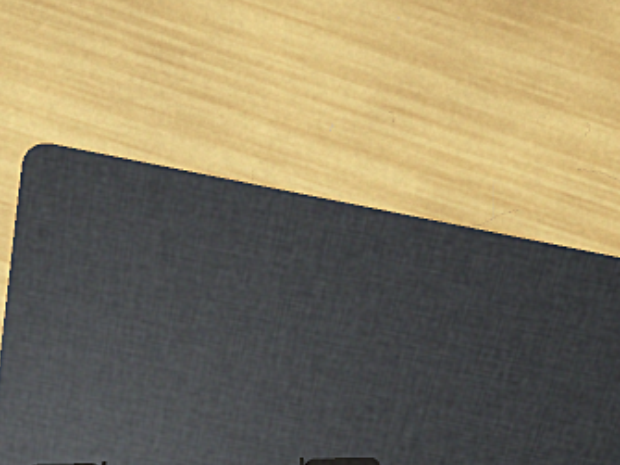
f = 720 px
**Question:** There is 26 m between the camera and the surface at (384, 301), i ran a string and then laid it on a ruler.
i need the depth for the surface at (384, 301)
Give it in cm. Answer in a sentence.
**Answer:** I think there's been a mix-up: it looks like 25.7 centimetres, not 26 m.

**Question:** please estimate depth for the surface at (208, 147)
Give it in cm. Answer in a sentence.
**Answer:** The surface at (208, 147) sits about 24.6 centimetres away.

